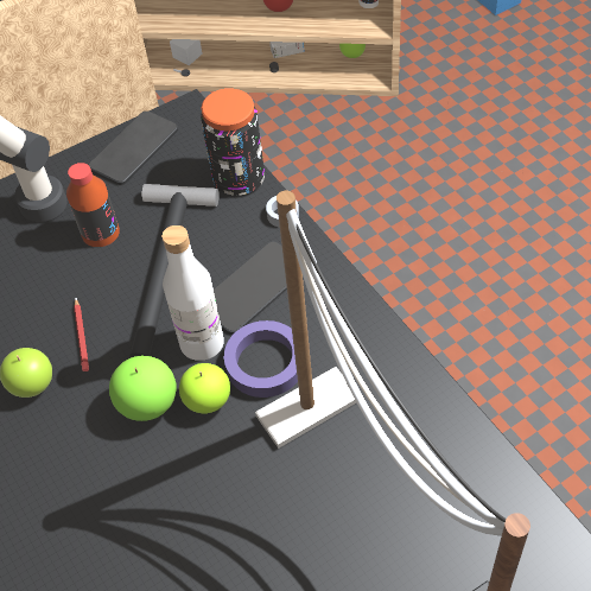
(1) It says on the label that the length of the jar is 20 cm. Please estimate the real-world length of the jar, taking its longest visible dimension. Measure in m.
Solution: 0.2
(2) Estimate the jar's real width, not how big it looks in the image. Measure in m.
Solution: 0.1
